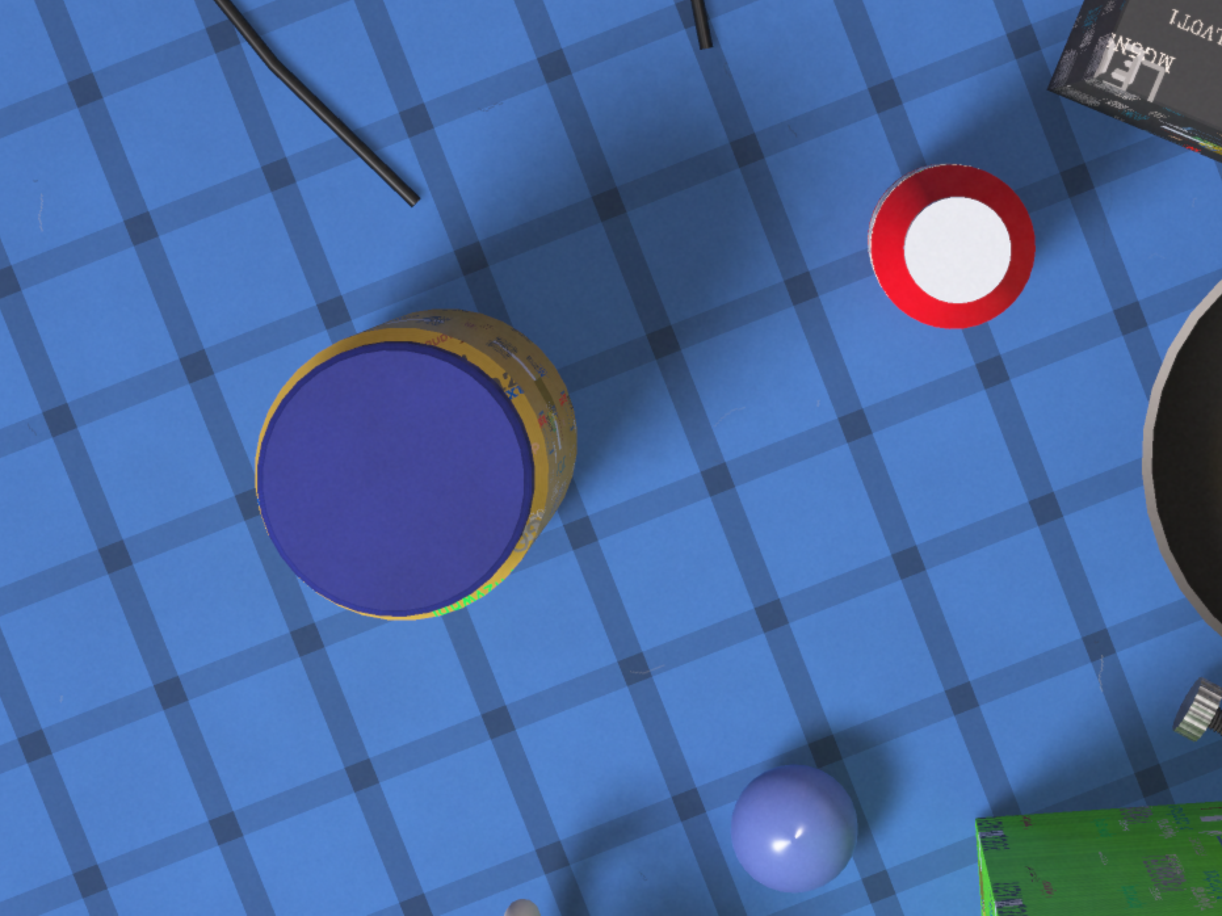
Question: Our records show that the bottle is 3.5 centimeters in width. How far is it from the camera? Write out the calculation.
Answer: Actual span ≈ 3.5 cm (your figure)
Opposite edges: (868, 246), (1034, 246)
Span in the image = 1034 - 868 = 166 px
Focal length ≈ 3690 px
Distance = focal length · actual span / span in the image = 3690 · 3.5 / 166 = 77.8 cm
